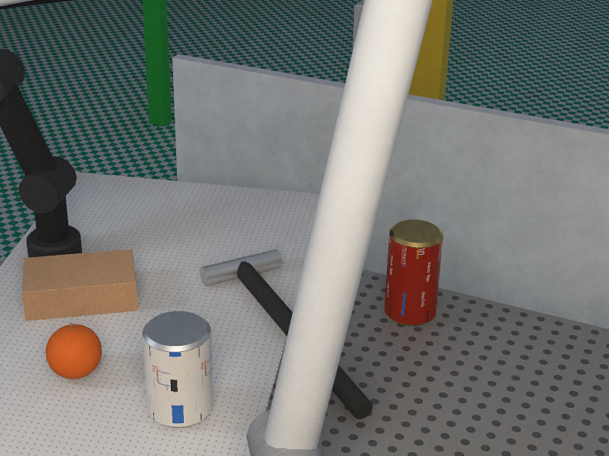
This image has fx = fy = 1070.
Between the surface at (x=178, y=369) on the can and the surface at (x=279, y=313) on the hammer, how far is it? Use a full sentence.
Going straight from the surface at (x=279, y=313) on the hammer to the surface at (x=178, y=369) on the can covers 230 millimetres.

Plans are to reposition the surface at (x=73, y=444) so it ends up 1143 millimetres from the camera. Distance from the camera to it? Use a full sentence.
In camera coordinates, the surface at (x=73, y=444) has a depth of 1157 millimetres.

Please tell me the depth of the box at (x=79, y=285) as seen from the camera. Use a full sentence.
Relative to the camera, the box at (x=79, y=285) sits at a depth of 1349 millimetres.

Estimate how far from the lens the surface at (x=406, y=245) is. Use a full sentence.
The depth at the surface at (x=406, y=245) is 1308 millimetres.

